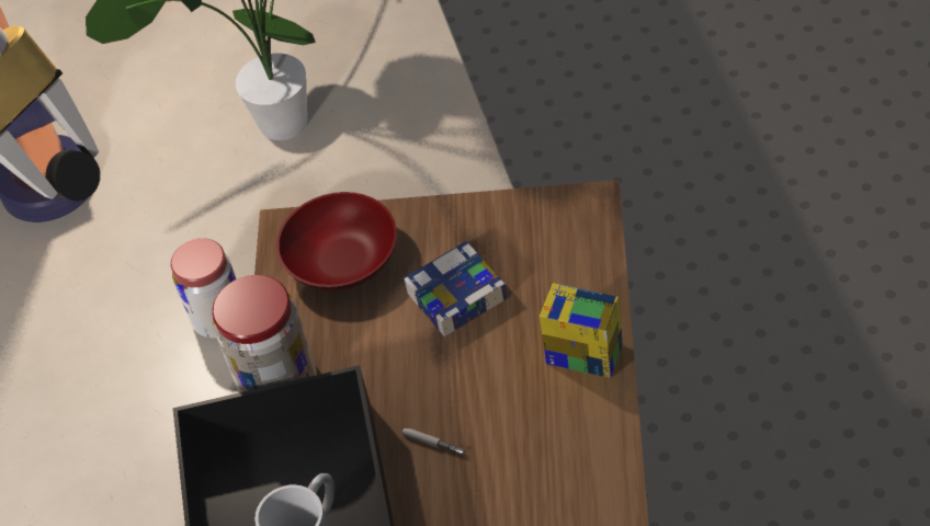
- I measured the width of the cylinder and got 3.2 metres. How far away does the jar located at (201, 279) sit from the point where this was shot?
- About 1.88 metres.
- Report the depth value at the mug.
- The camera is 1.74 metres from the mug.
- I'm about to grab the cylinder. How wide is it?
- That 3.2 metres doesn't fit this picture. I'd estimate 0.05 metres.
